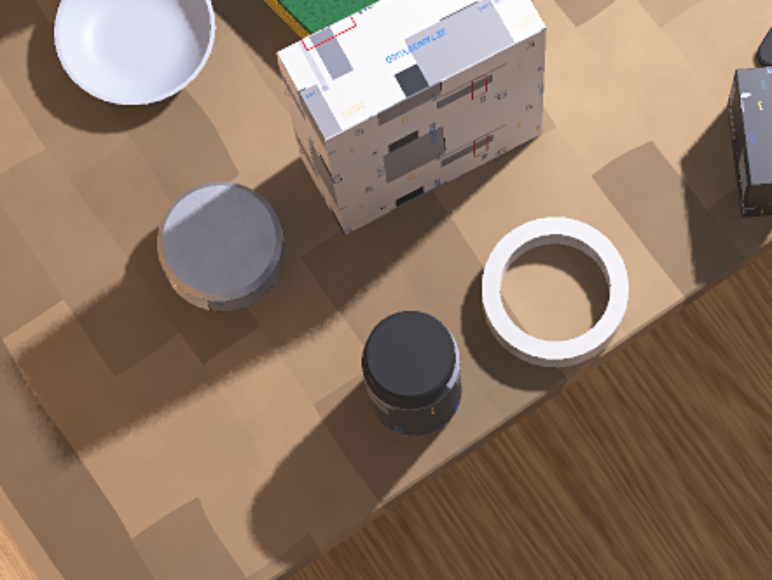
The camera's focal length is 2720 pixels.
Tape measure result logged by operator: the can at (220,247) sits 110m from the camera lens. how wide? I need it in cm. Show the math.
110m can't be right, so I'll go by the picture.
Depth ≈ 184.4 cm
Opposite edges: (158, 246), (283, 246)
Apparent size = 283 - 158 = 125 px
Physical size = depth · apparent size / focal length = 184.4 · 125 / 2720 = 8.5 cm
